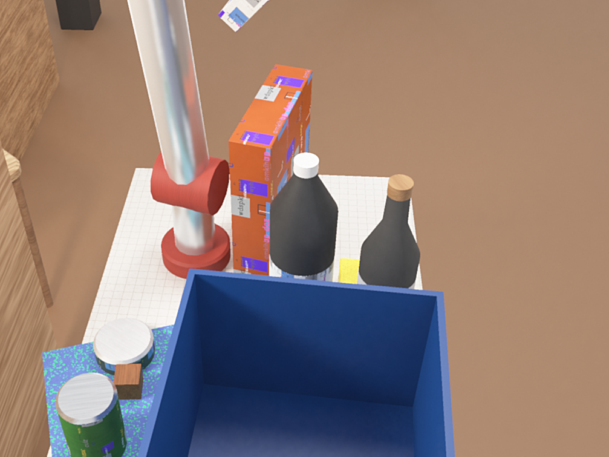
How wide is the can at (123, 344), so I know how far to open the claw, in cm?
8.3

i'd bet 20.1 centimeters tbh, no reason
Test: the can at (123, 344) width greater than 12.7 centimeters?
No

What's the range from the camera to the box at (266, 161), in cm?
101.9

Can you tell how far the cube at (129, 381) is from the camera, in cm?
103.1

